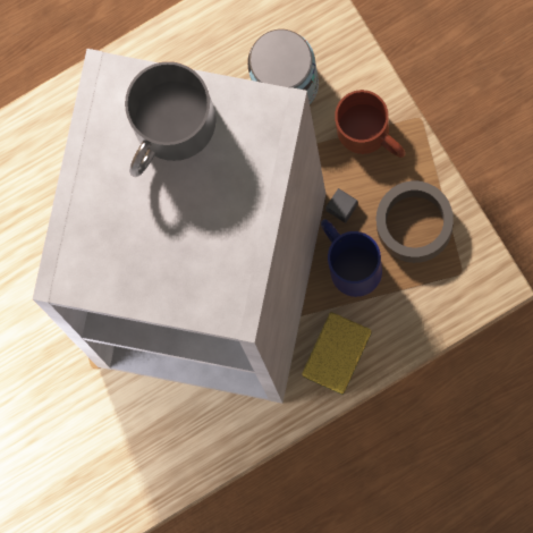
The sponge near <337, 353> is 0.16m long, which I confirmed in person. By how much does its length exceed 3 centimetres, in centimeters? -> That comes to 13 centimetres.
